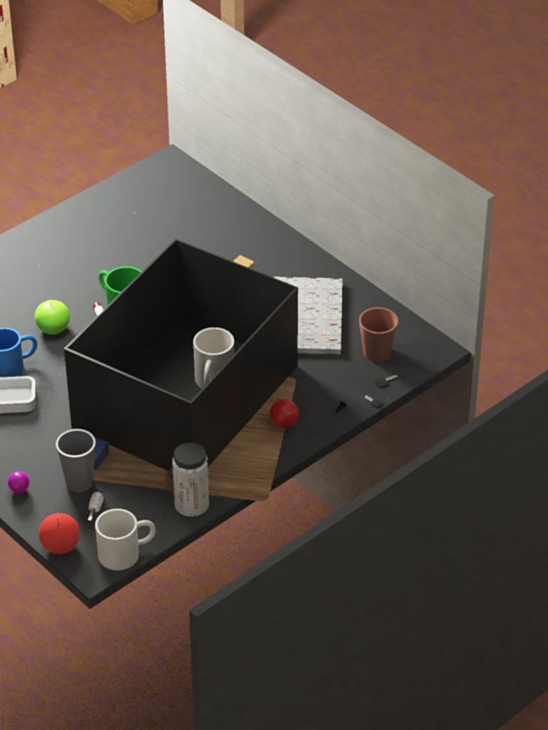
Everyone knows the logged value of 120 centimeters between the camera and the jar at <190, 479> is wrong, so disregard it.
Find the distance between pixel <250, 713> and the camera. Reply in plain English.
The camera is 394 centimeters from pixel <250, 713>.

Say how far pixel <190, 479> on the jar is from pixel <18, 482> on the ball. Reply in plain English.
~36 centimeters

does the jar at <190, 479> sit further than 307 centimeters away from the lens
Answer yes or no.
yes

